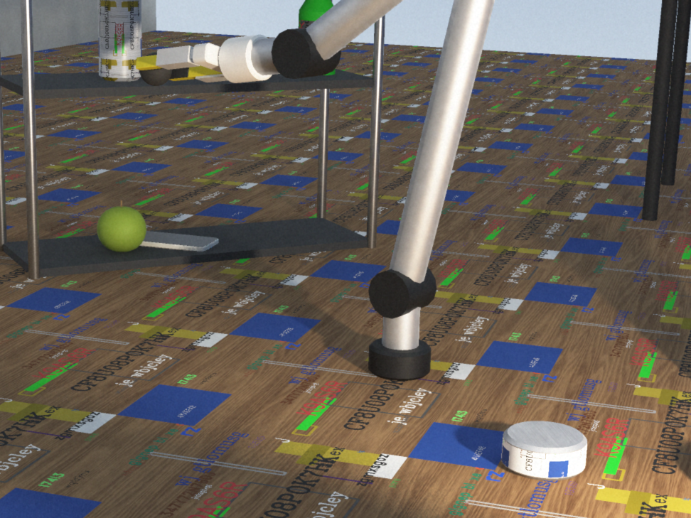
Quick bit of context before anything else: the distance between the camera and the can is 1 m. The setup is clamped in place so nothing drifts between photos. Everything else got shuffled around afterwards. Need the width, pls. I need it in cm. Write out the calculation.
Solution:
Depth = 100.0 cm (given)
Opposite edges: (502, 447), (586, 454)
Size in the image = sqrt((586 - 502)**2 + (454 - 447)**2) = 84 px
Focal length ~ 1420 px
True size = depth * size in the image / focal length = 100.0 * 84 / 1420 = 5.9 cm
